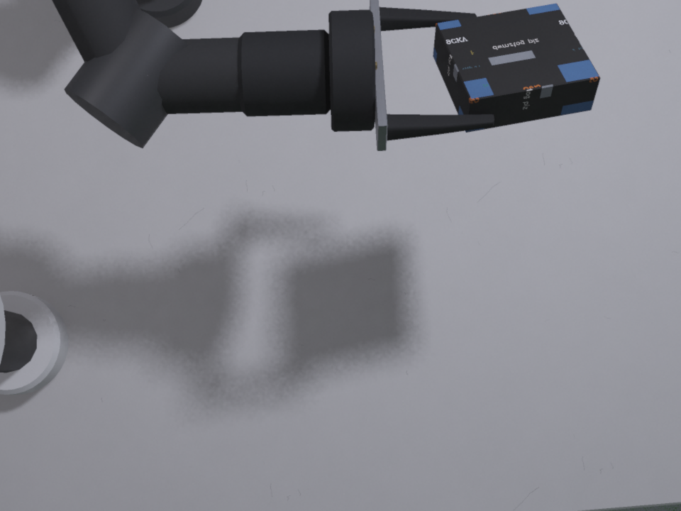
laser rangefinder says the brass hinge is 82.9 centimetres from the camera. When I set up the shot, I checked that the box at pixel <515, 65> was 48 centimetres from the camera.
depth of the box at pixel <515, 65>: 48 centimetres
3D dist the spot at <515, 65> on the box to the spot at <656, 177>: 29.3 centimetres
